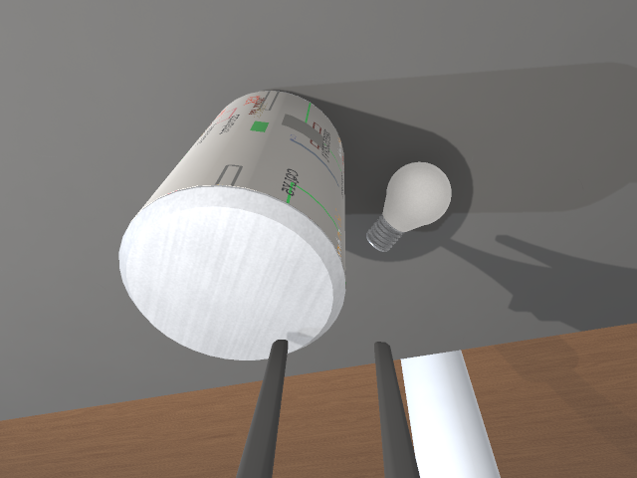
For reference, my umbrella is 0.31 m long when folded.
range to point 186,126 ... 0.211 m.
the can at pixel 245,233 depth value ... 0.114 m.
